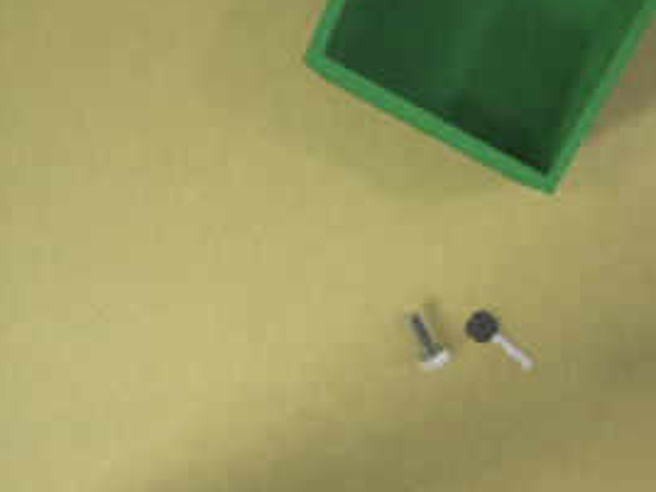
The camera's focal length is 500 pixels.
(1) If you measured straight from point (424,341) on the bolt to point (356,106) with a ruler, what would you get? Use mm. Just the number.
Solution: 140
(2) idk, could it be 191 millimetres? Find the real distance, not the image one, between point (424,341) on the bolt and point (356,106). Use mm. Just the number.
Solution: 140
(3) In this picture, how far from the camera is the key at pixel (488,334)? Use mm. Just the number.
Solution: 296
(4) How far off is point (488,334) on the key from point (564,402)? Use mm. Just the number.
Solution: 73
